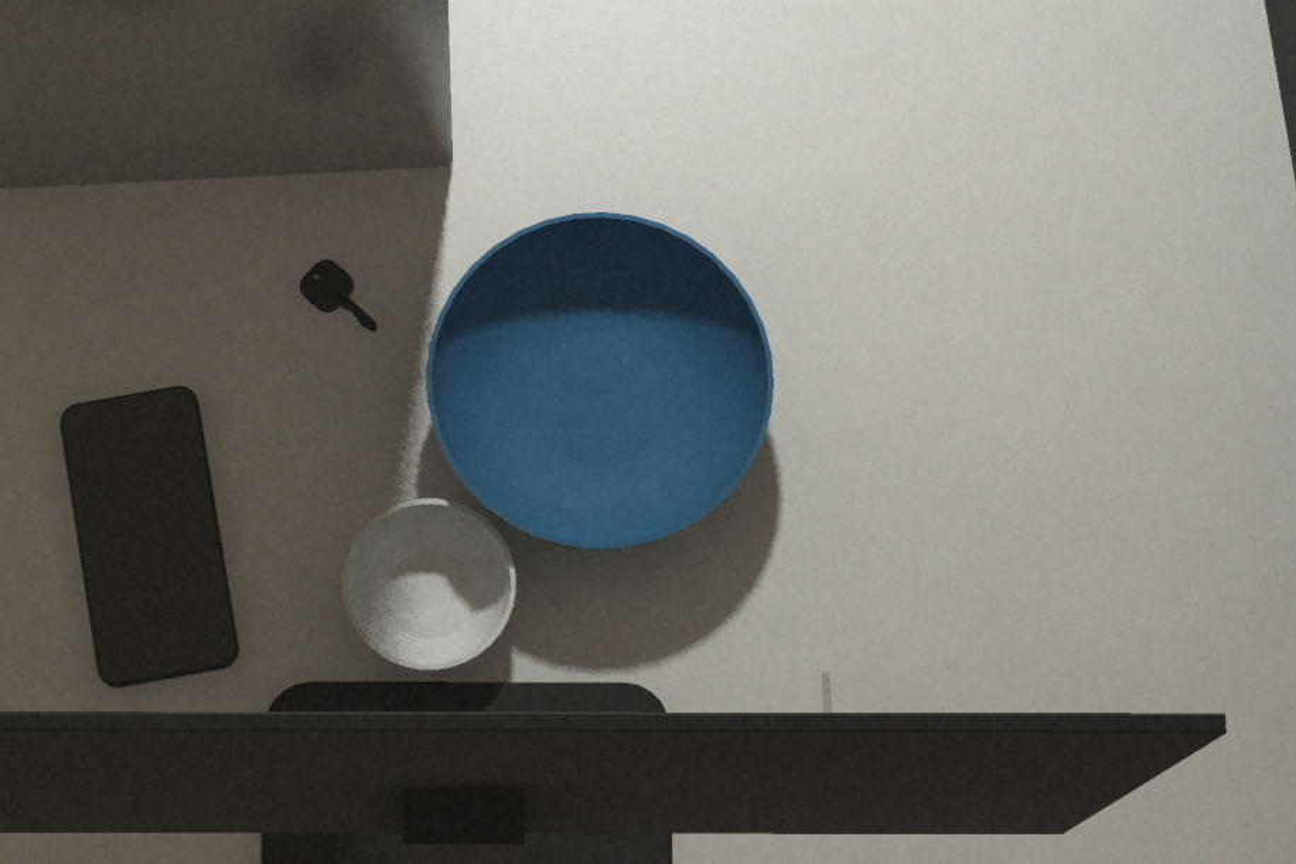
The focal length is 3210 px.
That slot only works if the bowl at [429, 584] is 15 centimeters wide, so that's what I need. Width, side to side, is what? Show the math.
Depth ≈ 174.1 cm
Endpoints: (343, 584), (515, 584)
Apparent size = 515 - 343 = 172 px
Real size = depth × apparent size / focal length = 174.1 × 172 / 3210 = 9.3 cm
